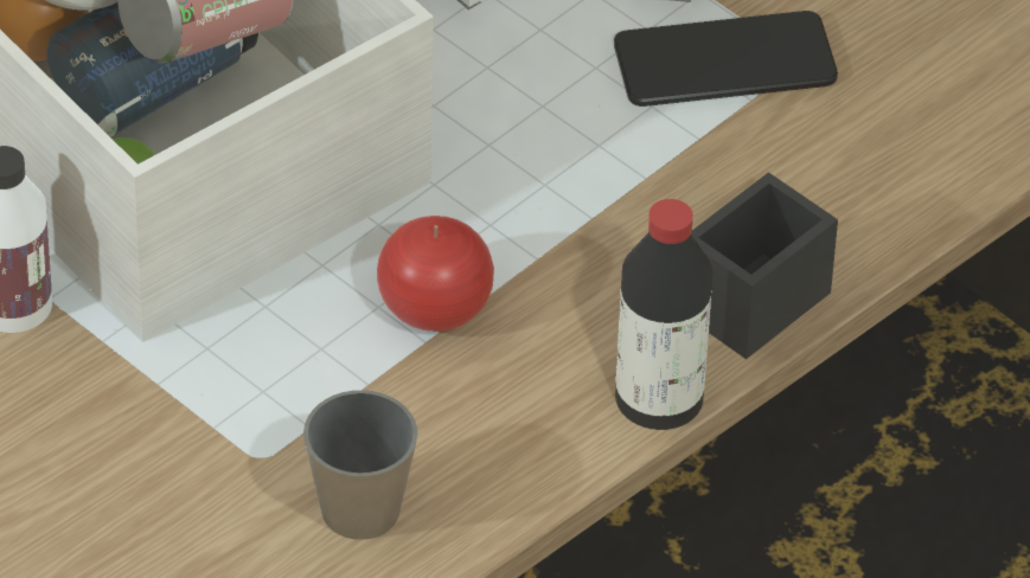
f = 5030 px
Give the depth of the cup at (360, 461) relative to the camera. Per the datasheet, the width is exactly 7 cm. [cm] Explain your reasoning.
Actual size = 7.0 cm (given)
Endpoints: (307, 452), (408, 475)
Size in pixels = sqrt((408 - 307)^2 + (475 - 452)^2) = 104 px
Distance from the camera = focal length * actual size / size in pixels = 5030 * 7.0 / 104 = 338.6 cm
